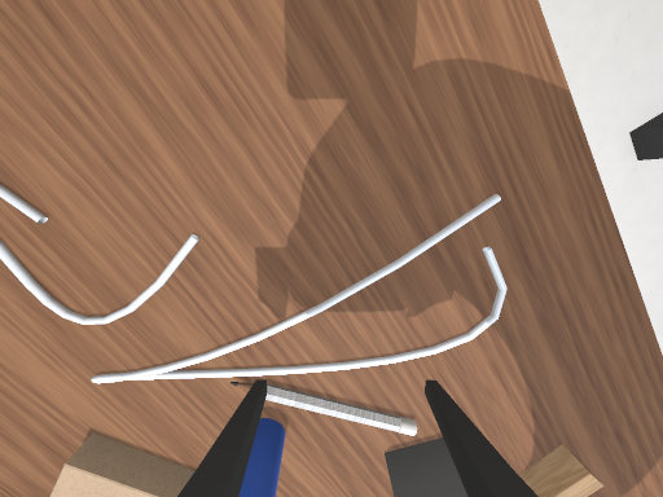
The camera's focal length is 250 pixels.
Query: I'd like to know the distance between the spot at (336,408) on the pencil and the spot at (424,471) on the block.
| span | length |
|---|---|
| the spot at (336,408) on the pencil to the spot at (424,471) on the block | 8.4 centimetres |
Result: 8.4 centimetres
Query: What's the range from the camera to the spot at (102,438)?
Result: About 19.4 centimetres
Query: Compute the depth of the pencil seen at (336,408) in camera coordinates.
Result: About 18.6 centimetres
